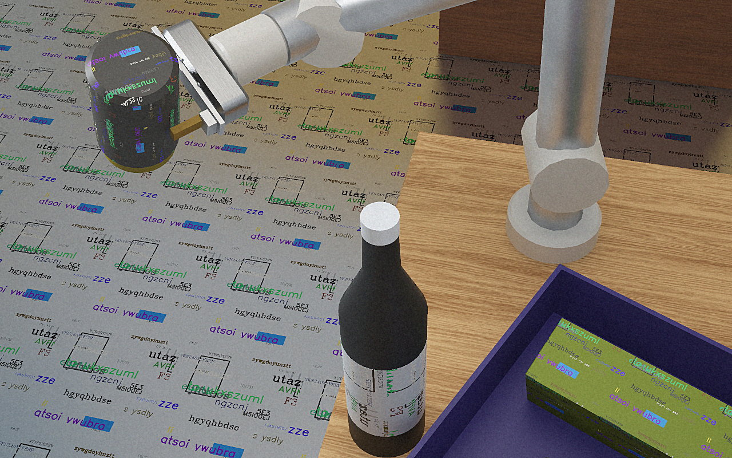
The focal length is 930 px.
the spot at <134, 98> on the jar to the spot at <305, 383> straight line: 1171 mm
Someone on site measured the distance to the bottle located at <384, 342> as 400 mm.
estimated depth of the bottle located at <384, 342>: 400 mm
